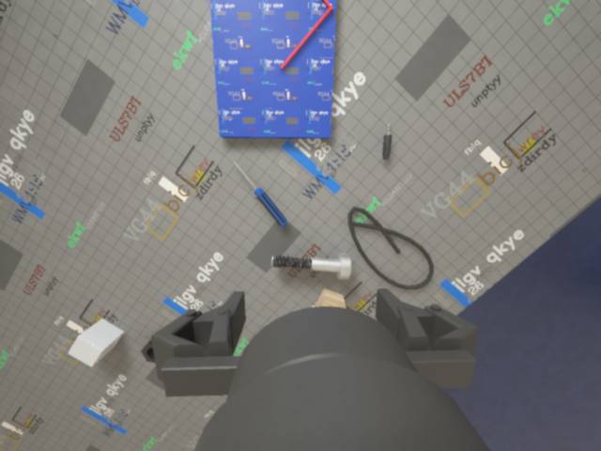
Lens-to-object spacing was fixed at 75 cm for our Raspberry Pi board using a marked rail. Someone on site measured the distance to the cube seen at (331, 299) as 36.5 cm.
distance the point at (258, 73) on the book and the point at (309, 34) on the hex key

I get 8 cm.

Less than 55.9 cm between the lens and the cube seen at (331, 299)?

Yes.

